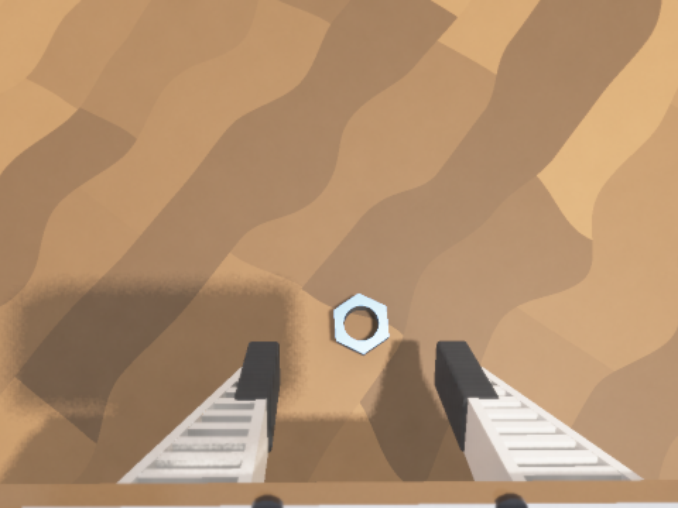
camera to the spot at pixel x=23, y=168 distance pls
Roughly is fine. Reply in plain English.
The distance from the camera to the spot at pixel x=23, y=168 is 20 cm.

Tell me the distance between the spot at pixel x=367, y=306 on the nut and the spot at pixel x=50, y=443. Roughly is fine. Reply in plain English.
The straight-line distance between the spot at pixel x=367, y=306 on the nut and the spot at pixel x=50, y=443 is 11 cm.

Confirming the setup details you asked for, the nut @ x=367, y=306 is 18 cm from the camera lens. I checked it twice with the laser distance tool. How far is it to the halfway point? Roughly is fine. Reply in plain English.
It works out to 9 cm.

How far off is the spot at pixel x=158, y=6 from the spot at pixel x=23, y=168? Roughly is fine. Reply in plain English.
The straight-line distance between the spot at pixel x=23, y=168 and the spot at pixel x=158, y=6 is 8 cm.

